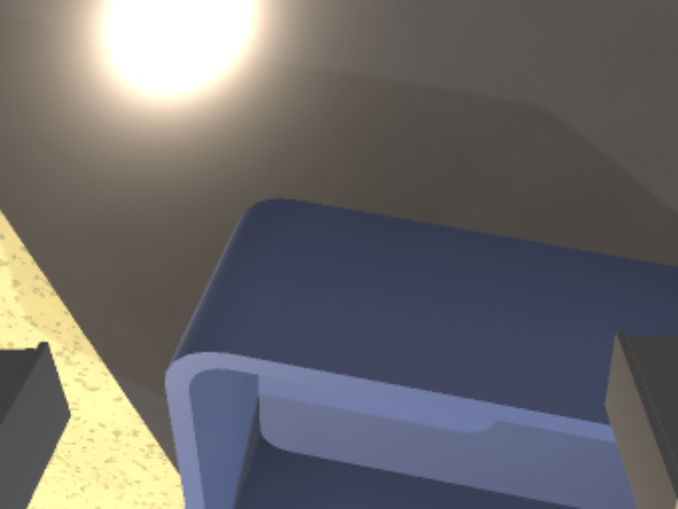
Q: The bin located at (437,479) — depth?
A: I'd say 287 millimeters.
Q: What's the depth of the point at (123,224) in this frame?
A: It's about 231 millimeters away.
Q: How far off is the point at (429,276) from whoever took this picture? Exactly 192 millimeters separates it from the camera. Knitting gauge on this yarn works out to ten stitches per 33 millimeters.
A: 192 millimeters from the camera.
